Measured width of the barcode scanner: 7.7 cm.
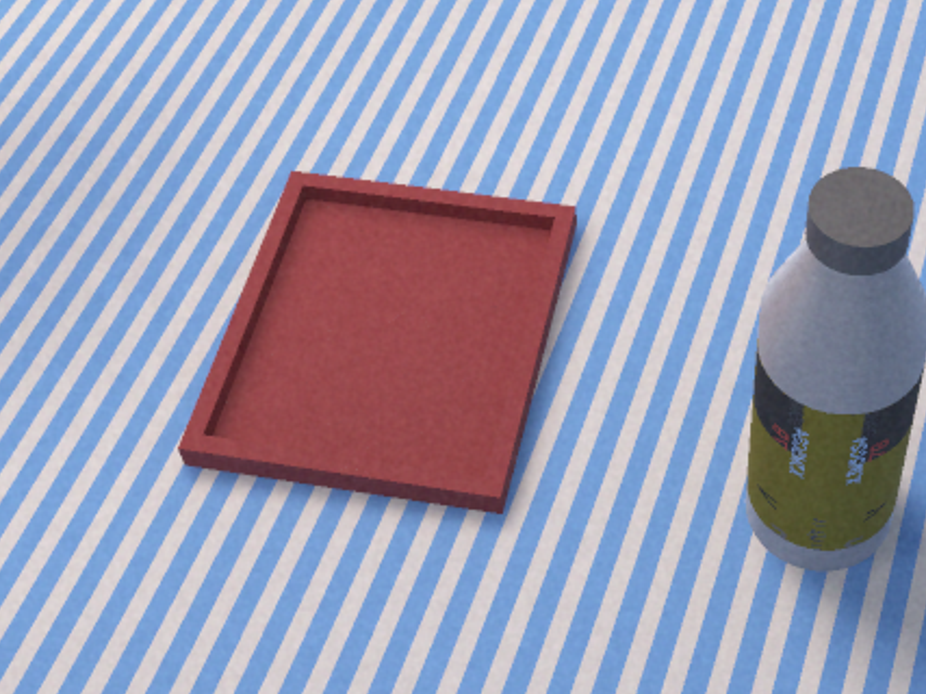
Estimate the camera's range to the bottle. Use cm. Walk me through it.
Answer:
Physical span ≈ 5.0 cm
Edges: (755, 361), (919, 375)
Span in the image = sqrt((919 - 755)^2 + (375 - 361)^2) = 165 px
Focal length ≈ 1660 px
Distance = focal length * physical span / span in the image = 1660 * 5.0 / 165 = 50.3 cm
